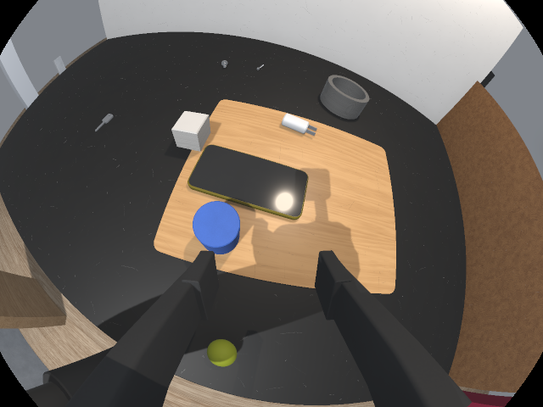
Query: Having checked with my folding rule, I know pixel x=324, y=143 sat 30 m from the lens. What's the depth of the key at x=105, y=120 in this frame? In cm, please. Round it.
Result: Roughly 24 cm from the viewpoint.
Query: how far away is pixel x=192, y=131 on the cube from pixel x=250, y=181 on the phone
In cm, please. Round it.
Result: Roughly 10 cm.
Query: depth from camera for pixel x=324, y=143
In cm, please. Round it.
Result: It looks closer to 30 cm, so I'd double-check that 30 m.
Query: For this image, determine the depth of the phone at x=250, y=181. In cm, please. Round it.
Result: 24 cm from the camera.
